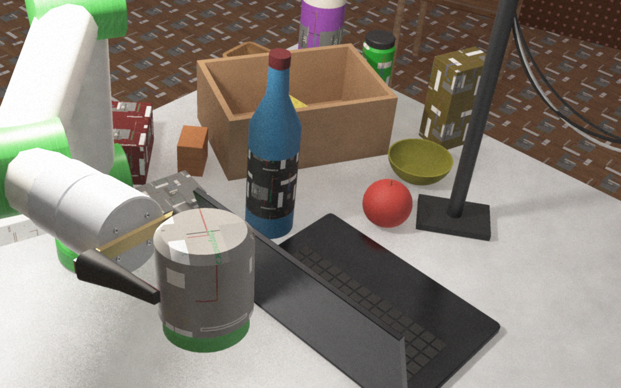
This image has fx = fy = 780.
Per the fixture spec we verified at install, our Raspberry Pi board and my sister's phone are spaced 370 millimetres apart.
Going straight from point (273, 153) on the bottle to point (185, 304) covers 530 millimetres.
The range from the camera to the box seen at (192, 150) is 1278 millimetres.
